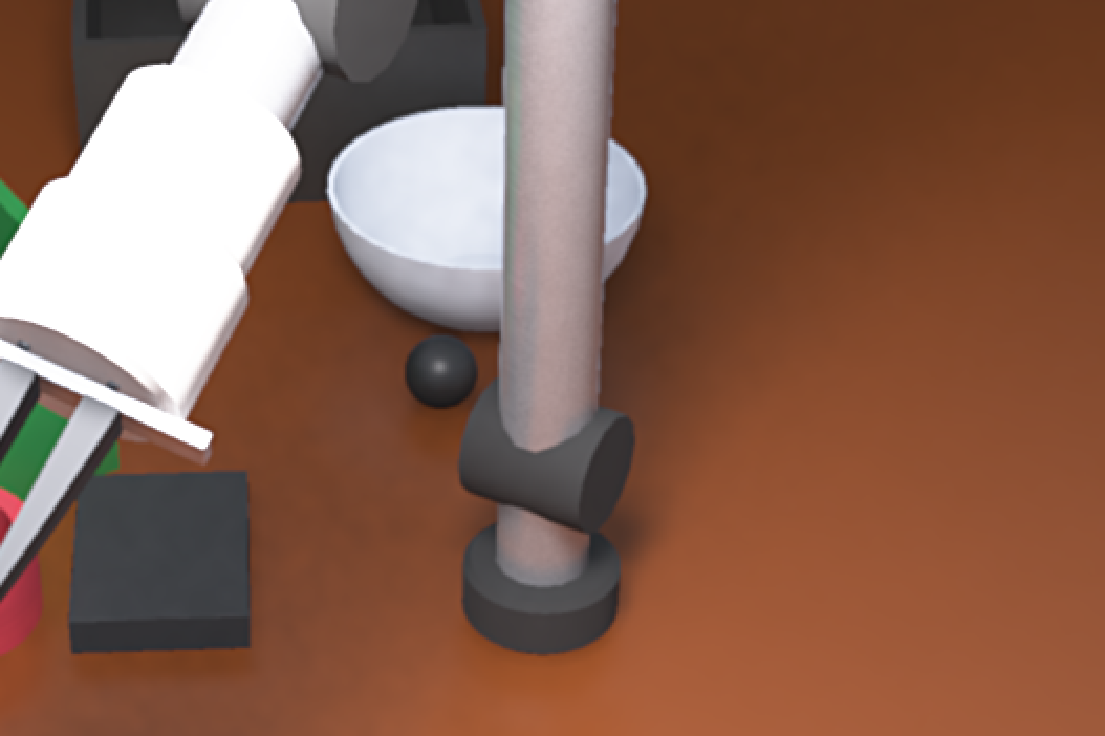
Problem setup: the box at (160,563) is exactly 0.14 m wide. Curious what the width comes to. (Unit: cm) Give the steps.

Actual size = 14.0 cm (from the question)
There's nothing to calculate: the width is 14.0 cm.
